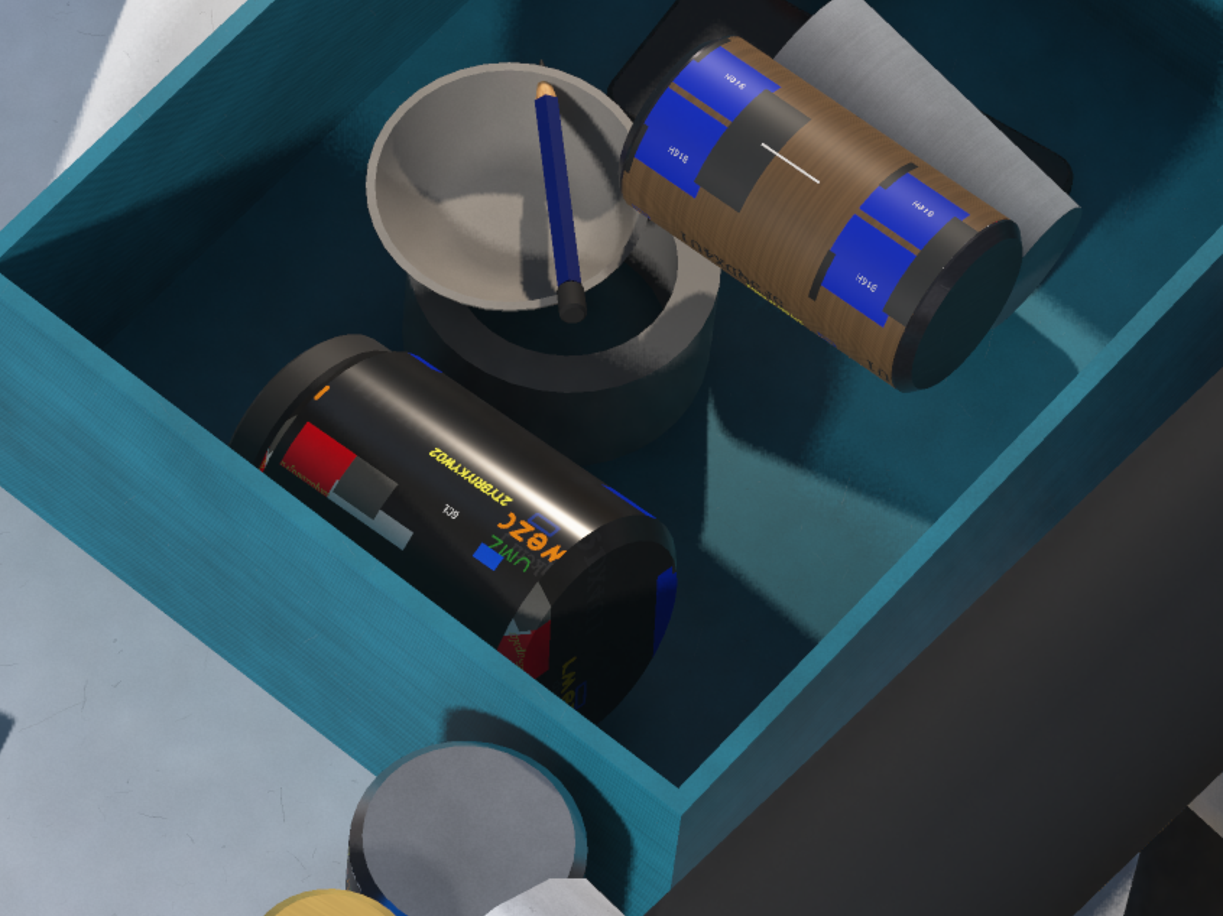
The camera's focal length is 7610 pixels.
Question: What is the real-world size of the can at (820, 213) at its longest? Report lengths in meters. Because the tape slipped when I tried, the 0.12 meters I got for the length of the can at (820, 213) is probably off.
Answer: 0.13 meters

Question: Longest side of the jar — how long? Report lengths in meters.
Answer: 0.15 meters

